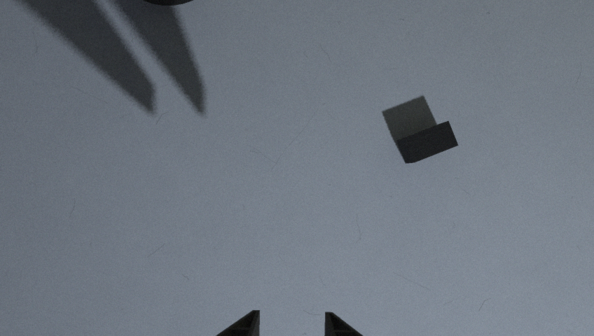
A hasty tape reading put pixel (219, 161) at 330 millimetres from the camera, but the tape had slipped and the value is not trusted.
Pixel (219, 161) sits 280 millimetres from the camera.
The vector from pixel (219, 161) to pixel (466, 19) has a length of 213 millimetres.
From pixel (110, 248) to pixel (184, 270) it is 56 millimetres.
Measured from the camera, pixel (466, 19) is 285 millimetres away.
